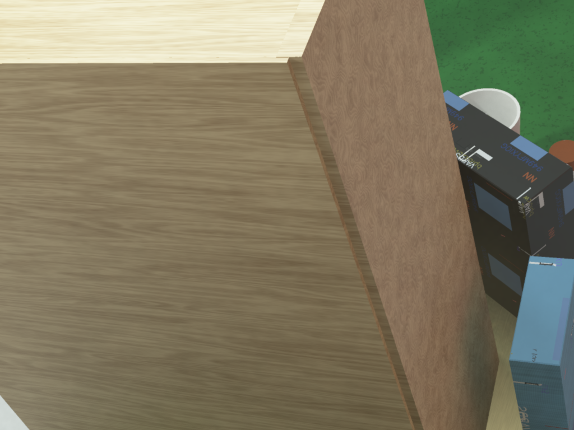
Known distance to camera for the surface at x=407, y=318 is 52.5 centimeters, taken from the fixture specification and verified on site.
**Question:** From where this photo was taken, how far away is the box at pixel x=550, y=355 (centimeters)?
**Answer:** 60.5 centimeters

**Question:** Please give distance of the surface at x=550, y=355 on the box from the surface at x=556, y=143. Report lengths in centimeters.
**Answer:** 19.3 centimeters

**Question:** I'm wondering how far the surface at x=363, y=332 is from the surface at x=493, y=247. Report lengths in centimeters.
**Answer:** 25.4 centimeters

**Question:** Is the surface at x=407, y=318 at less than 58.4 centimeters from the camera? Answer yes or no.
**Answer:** yes

